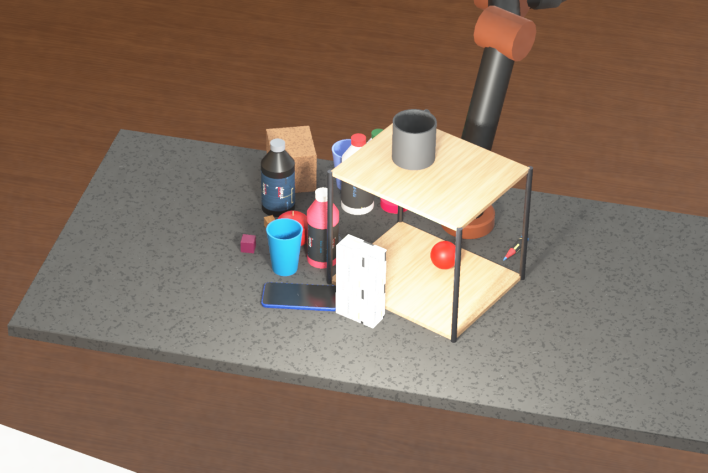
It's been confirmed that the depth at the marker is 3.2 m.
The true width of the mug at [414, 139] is 0.06 m.
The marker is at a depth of 3.2 m.
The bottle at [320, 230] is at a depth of 3.13 m.
